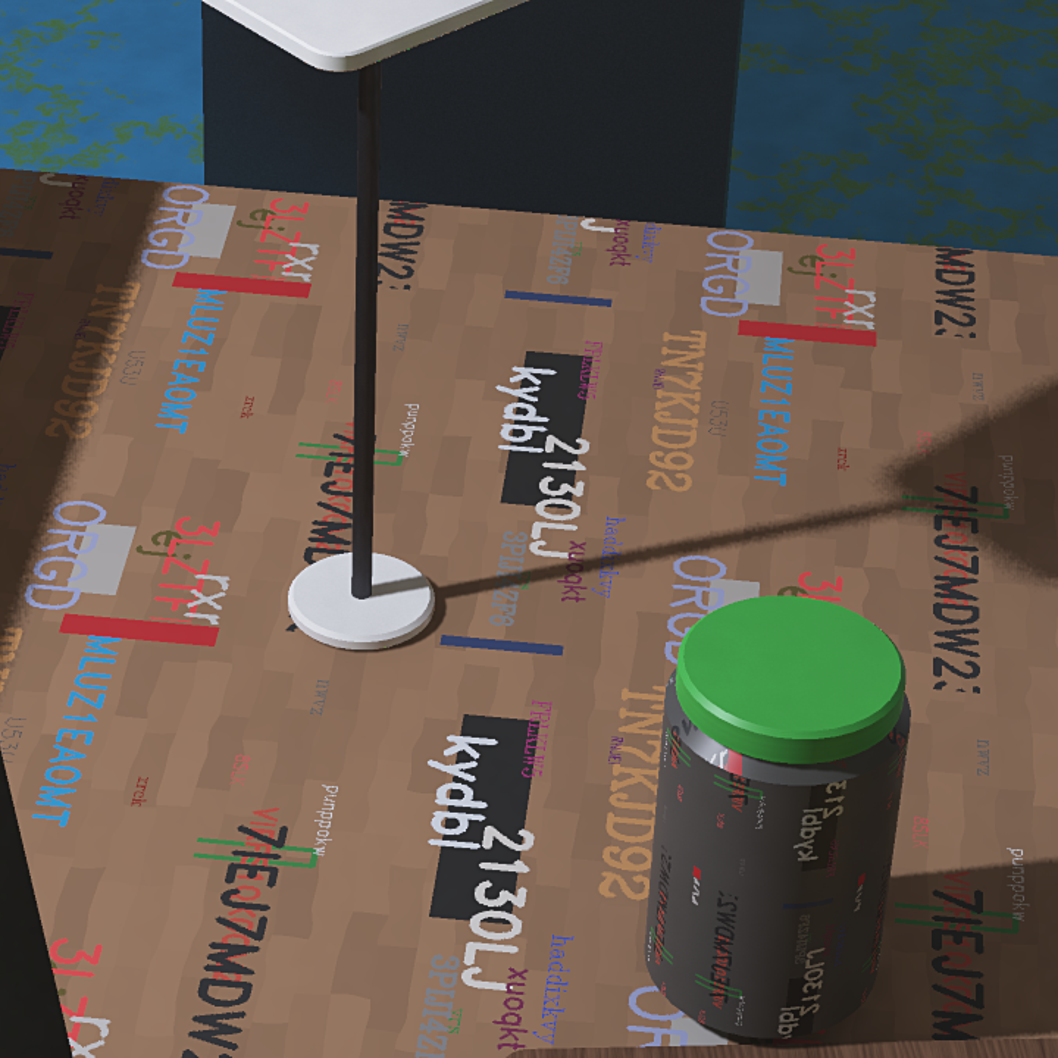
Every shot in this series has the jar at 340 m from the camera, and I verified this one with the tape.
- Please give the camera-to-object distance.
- Roughly 1.26 m. The 340 m figure must have the wrong number or unit.
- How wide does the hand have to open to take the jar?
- Around 0.09 m
